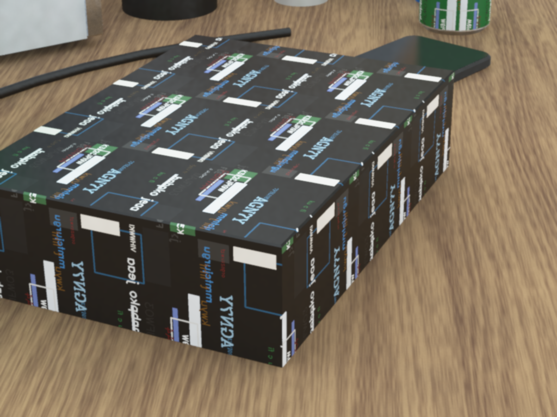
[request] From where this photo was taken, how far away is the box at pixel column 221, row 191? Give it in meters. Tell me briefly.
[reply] Roughly 0.522 m.
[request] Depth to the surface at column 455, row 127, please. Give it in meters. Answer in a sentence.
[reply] It's about 0.739 m away.
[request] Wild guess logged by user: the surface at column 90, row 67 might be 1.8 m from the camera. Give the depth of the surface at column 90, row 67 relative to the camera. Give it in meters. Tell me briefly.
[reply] Roughly 0.83 m from the viewpoint.
